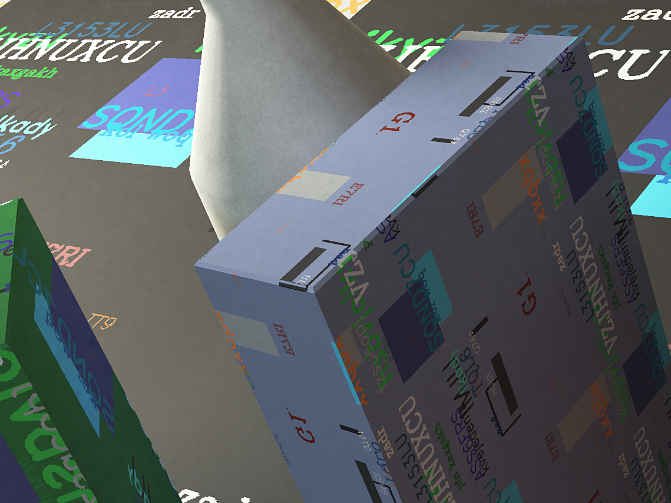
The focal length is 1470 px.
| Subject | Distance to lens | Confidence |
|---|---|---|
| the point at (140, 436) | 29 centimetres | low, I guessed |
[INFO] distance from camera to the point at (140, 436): 38.5 centimetres.
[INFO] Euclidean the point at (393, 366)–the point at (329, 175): 4.5 centimetres.
